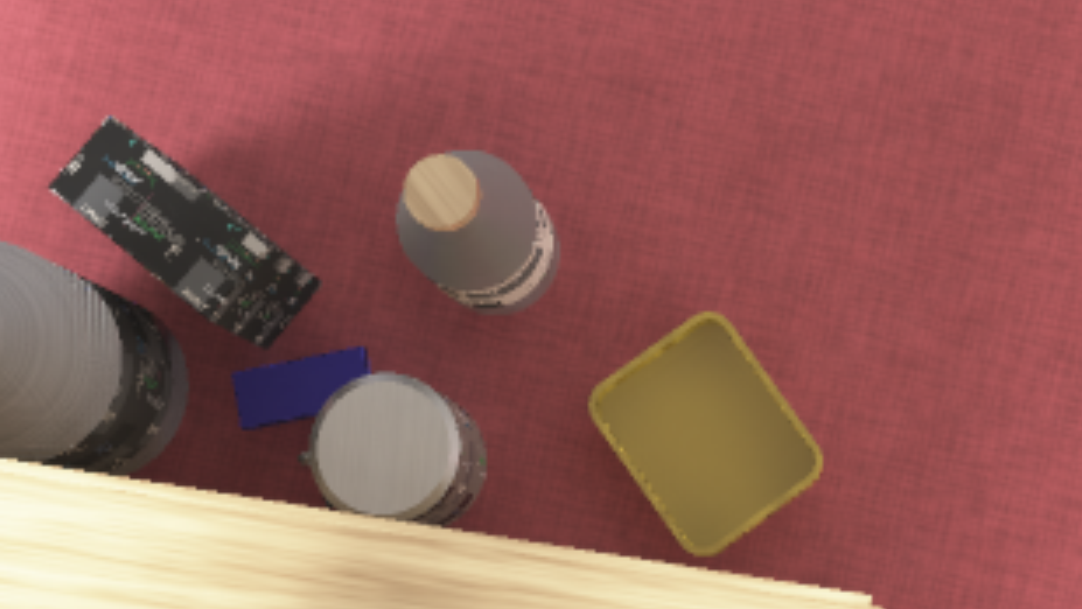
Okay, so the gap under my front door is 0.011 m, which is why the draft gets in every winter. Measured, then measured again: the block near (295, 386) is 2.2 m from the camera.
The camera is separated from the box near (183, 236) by 2 m.
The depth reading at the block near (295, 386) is 2.2 m.
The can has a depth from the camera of 2.1 m.
